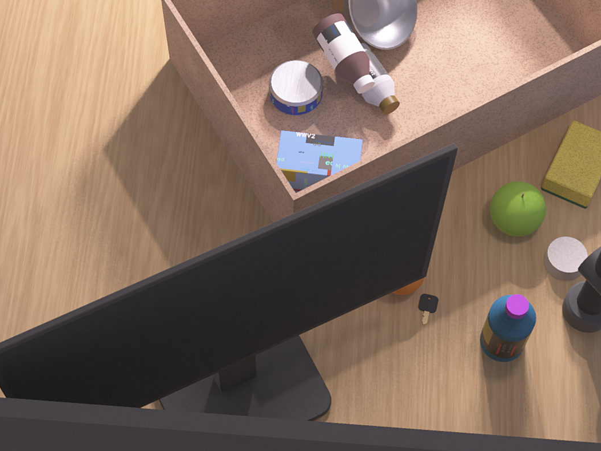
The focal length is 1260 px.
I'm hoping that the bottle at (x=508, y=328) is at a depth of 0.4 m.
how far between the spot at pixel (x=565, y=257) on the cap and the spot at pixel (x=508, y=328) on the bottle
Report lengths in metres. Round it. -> 0.2 m
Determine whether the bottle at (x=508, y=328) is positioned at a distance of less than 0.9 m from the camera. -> no
